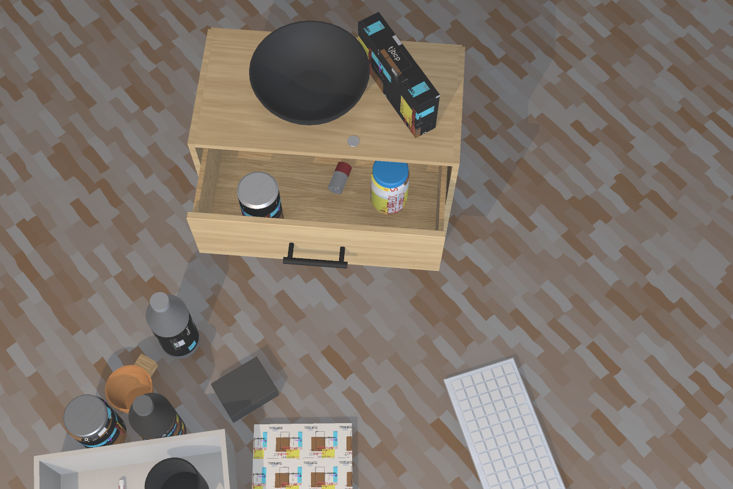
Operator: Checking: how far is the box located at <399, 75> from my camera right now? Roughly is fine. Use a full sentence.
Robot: The camera is separated from the box located at <399, 75> by 5 feet.
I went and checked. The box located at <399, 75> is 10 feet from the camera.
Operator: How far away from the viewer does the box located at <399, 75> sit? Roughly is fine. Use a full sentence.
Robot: The depth of the box located at <399, 75> is 10 feet.
